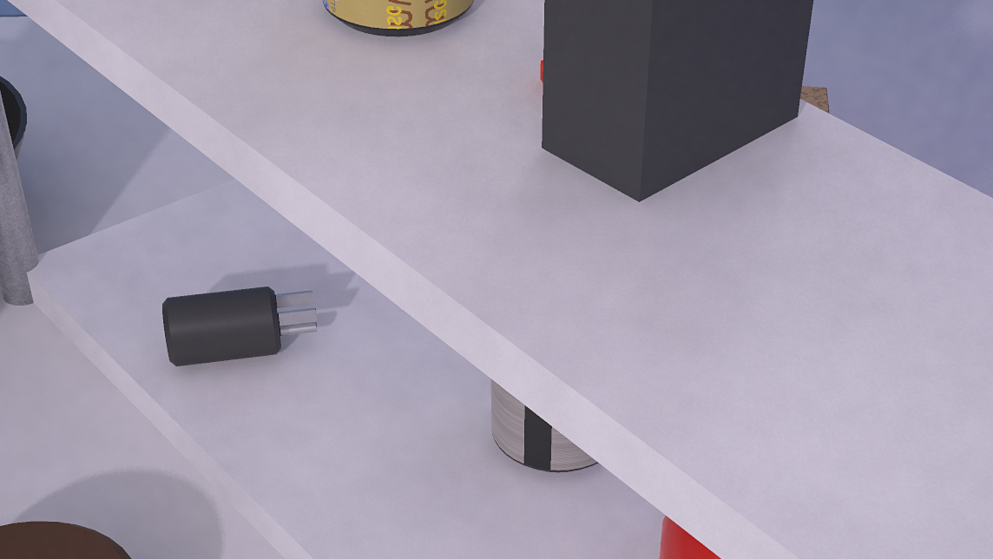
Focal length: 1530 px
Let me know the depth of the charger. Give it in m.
0.635
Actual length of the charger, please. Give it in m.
0.062
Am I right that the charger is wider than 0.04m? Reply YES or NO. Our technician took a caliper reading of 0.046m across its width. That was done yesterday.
YES.
